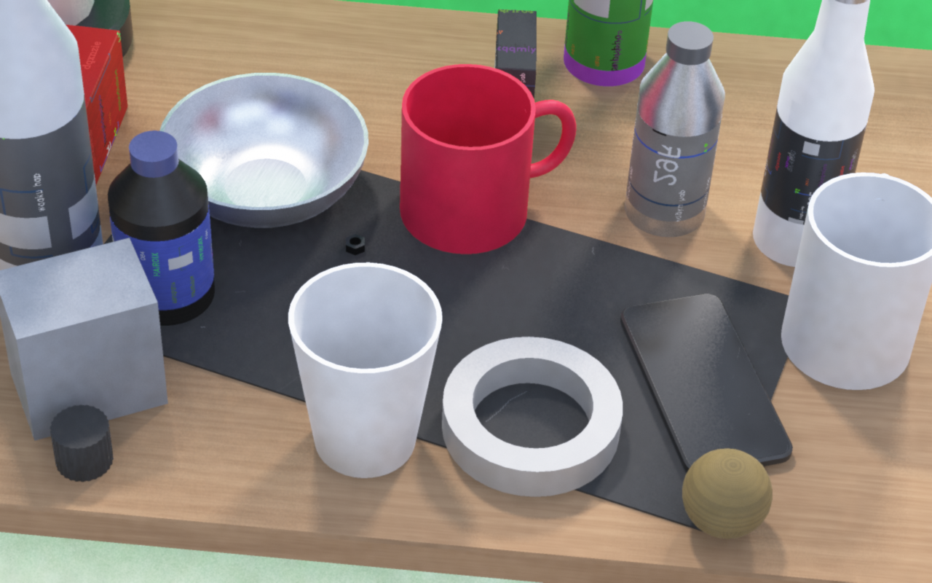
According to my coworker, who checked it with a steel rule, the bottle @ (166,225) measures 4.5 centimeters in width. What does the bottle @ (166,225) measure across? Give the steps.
True span ≈ 4.5 cm (given)
No estimate is needed, so the answer is 4.5 cm.
